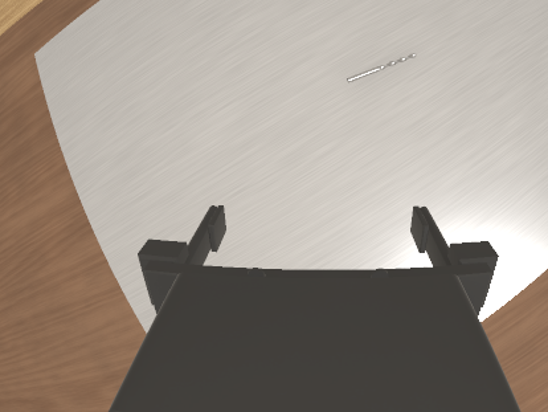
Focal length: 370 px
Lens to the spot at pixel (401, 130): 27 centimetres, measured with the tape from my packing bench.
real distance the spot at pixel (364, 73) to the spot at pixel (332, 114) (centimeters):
4
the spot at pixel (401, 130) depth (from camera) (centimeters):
27
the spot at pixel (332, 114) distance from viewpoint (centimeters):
28
